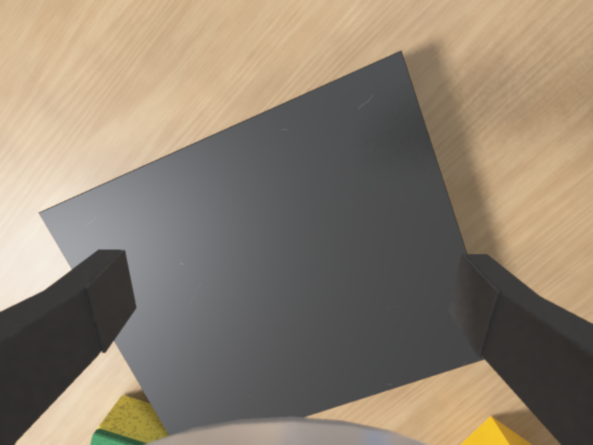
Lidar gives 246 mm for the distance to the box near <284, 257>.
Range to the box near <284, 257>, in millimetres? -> Using the given value, 246 mm.
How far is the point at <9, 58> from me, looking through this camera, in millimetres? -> 256 mm.
